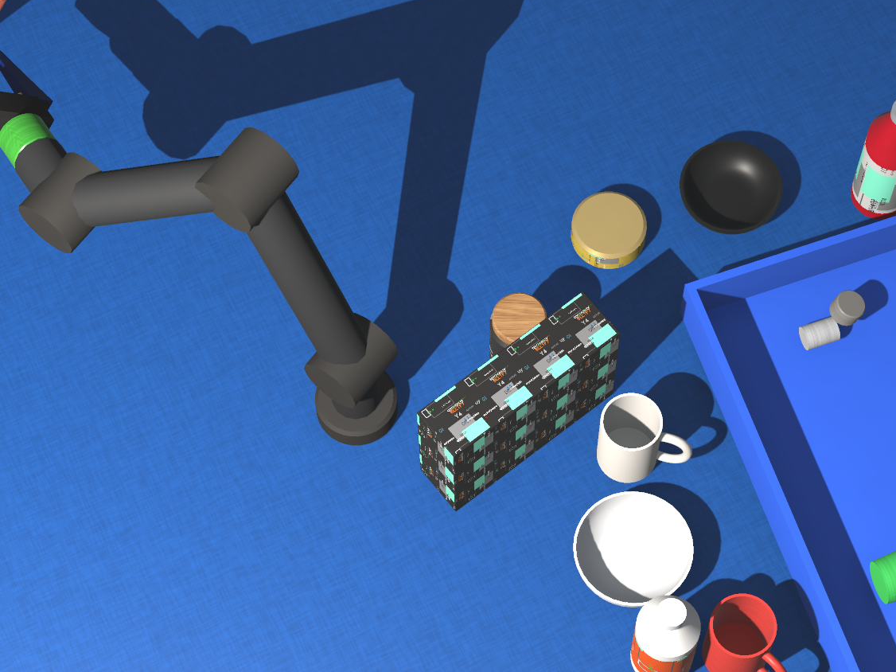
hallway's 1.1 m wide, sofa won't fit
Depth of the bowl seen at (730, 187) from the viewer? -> approx. 2.82 m
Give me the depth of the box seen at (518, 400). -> approx. 2.54 m
